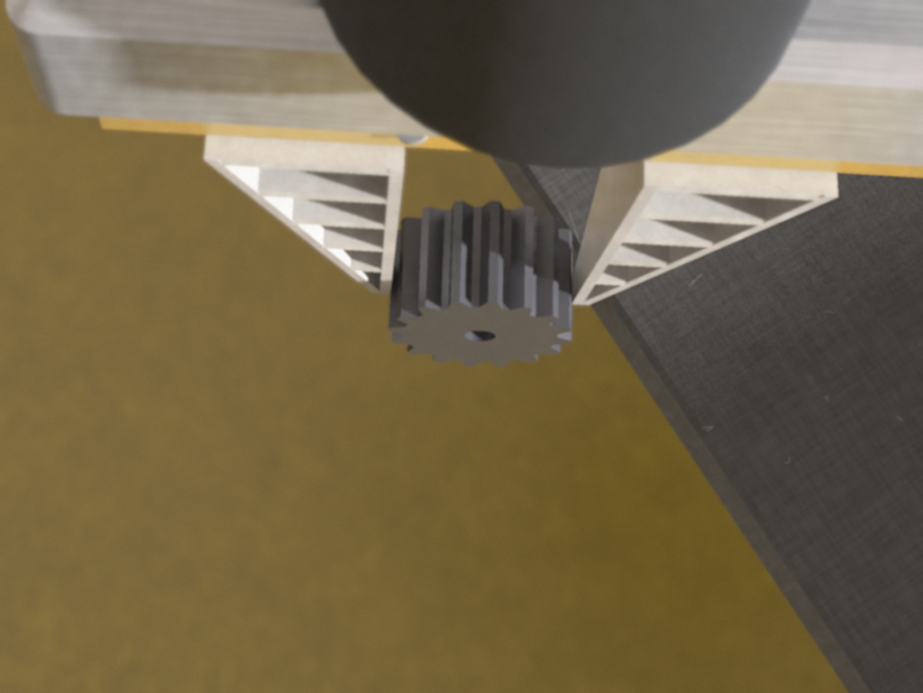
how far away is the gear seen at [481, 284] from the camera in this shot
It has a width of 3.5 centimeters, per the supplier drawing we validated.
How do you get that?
Real size = 3.5 cm (from the question)
Edge pixels: (391, 282), (570, 284)
Size in the image = sqrt((570 - 391)**2 + (284 - 282)**2) = 179 px
Focal length ~ 1610 px
Distance = focal length * real size / size in the image = 1610 * 3.5 / 179 = 31.5 cm
